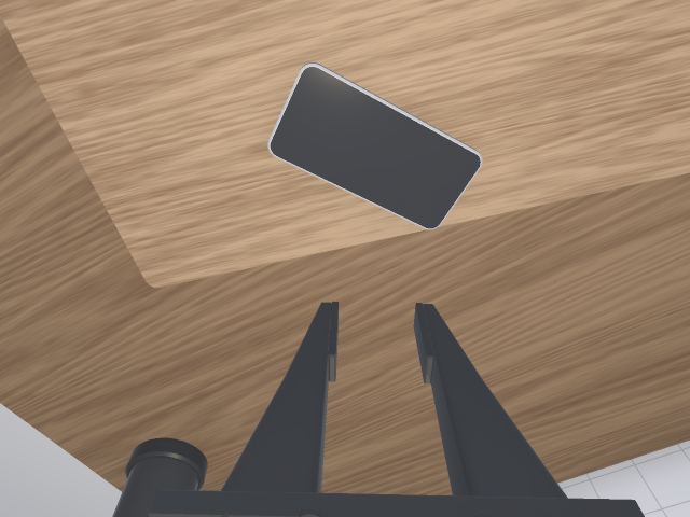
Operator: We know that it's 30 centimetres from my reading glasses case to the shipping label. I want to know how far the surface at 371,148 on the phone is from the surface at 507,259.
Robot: 16.7 centimetres
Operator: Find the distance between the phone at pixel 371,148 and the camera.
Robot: 36.6 centimetres
